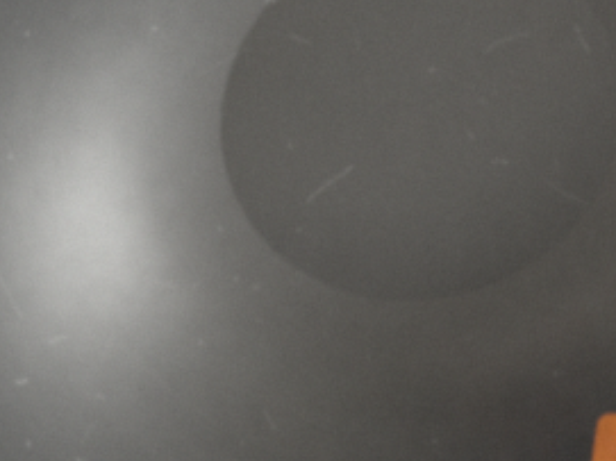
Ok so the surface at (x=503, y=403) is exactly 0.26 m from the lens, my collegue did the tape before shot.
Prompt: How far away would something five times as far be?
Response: 1.3 m

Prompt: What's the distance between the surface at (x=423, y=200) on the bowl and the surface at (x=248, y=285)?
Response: 0.04 m

